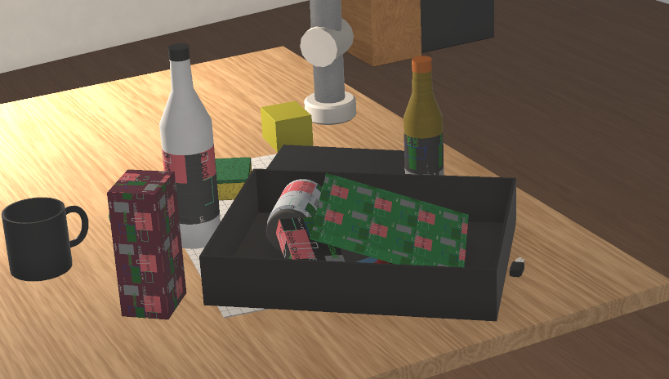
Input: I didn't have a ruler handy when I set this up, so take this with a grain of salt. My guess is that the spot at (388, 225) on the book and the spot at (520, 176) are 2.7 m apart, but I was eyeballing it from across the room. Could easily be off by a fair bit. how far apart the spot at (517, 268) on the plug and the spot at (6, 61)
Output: About 3.77 m, straight-line.
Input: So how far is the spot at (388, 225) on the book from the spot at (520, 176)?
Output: 2.36 m
